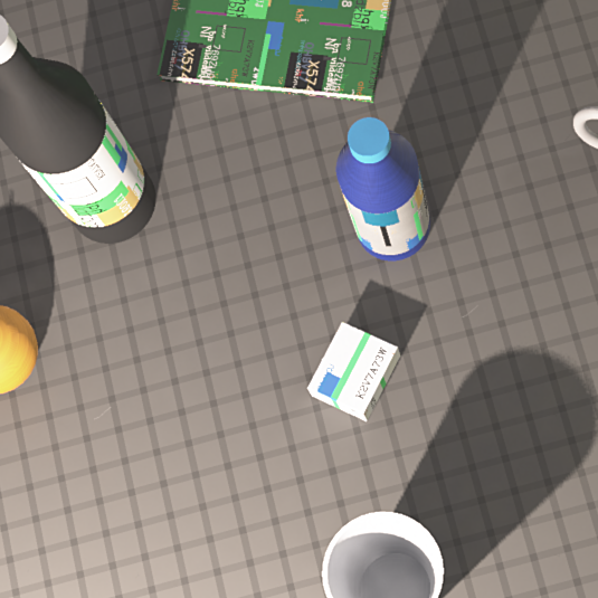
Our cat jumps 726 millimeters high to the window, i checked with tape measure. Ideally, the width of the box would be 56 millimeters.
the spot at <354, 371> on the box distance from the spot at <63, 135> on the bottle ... 289 millimeters
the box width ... 54 millimeters
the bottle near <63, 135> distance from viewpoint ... 1097 millimeters
